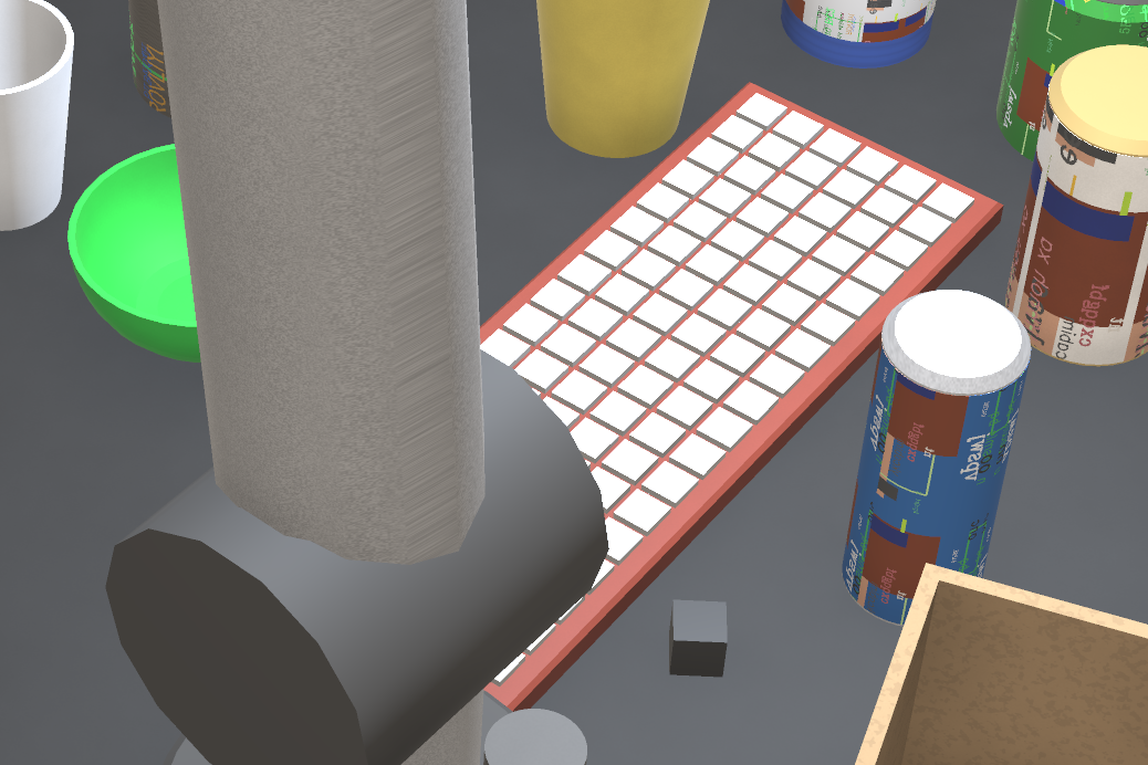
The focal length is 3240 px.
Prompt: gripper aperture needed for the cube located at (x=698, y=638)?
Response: That'd be about 2.1 cm.

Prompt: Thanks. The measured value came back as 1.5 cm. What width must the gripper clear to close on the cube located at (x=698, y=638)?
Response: From what you told me, 1.5 cm.

